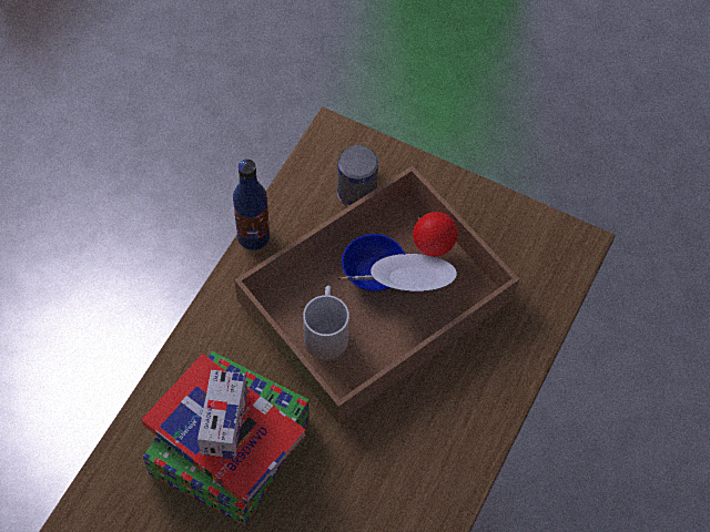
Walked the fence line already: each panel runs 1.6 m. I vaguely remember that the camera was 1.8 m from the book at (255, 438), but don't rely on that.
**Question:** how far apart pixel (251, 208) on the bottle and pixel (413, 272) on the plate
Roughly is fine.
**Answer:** Approximately 0.3 m.

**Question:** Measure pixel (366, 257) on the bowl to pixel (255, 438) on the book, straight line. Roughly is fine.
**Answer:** It comes to 0.4 m.

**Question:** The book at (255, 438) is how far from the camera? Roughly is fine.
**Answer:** Close to 2.1 m.

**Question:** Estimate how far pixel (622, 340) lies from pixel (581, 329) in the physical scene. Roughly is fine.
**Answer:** approx 0.1 m

